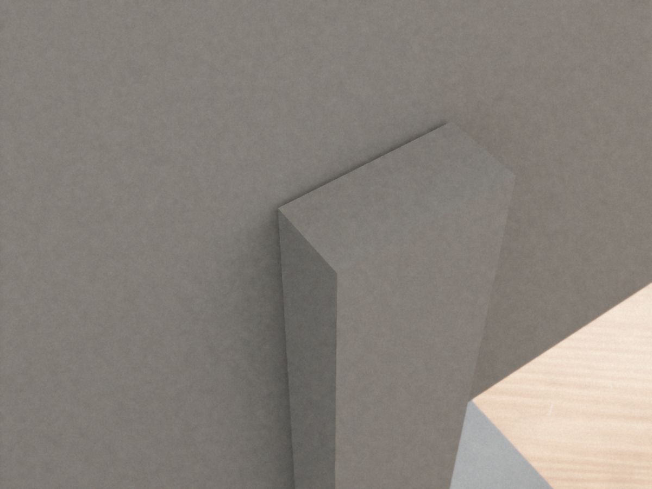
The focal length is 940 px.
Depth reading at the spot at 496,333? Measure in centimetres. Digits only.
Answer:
36.5
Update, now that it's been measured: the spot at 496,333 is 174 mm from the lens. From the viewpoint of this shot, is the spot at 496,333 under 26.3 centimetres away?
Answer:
Yes
